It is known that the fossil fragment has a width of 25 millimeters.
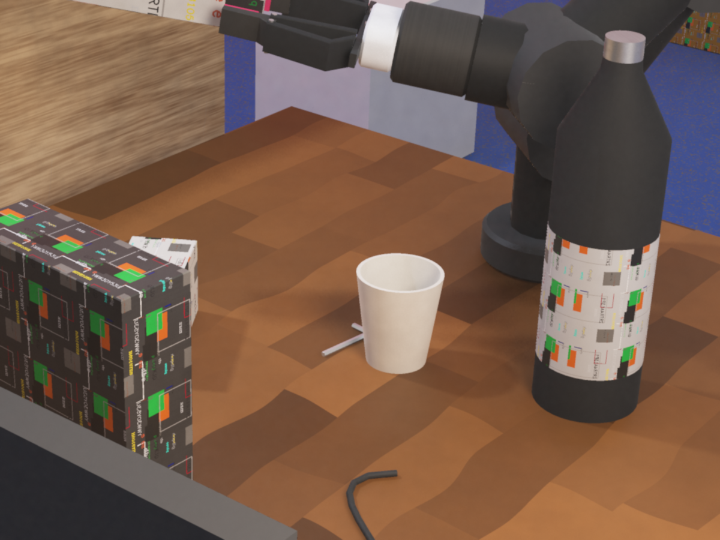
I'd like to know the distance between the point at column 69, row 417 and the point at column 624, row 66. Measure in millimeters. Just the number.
478
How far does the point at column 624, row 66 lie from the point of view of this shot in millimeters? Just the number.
1180
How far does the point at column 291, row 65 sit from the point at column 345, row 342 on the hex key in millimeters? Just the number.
1808
